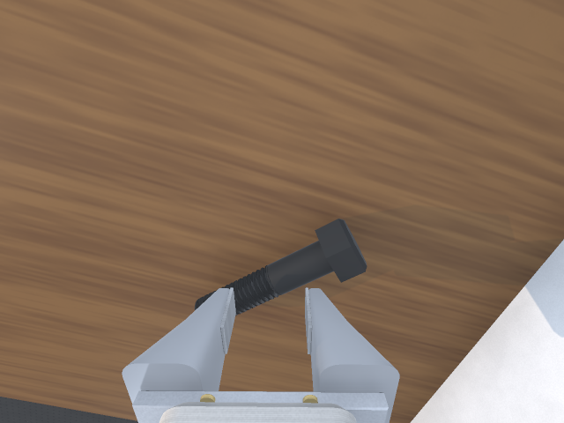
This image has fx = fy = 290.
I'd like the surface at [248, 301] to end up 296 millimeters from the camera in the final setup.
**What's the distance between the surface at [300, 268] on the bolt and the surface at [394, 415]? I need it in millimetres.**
196

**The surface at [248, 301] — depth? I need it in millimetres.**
172

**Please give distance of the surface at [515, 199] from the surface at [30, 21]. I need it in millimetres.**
265

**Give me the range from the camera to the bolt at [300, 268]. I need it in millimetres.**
162

